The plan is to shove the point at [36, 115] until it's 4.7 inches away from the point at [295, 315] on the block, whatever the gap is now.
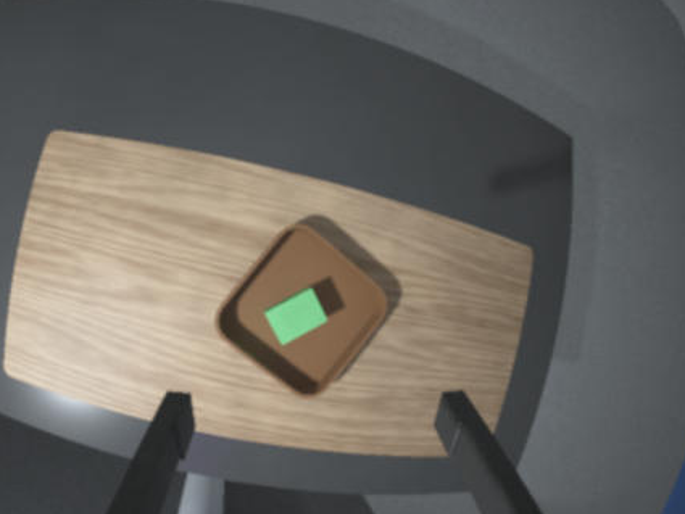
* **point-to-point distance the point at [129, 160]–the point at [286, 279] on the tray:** 8.1 inches
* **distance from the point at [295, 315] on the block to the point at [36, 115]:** 14.8 inches
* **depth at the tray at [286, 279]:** 14.3 inches
